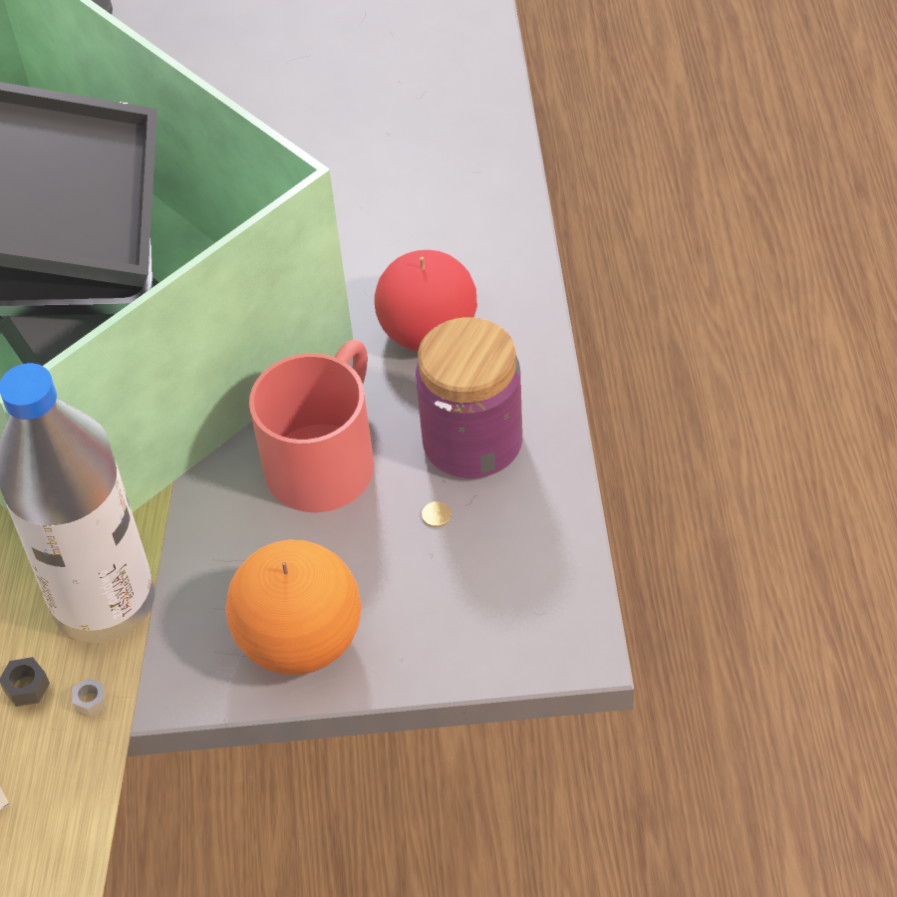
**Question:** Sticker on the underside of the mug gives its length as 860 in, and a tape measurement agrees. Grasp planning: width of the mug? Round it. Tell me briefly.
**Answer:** 3 in

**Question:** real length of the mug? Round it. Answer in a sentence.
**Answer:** Roughly 4 in. The 860 in figure must have the wrong number or unit.

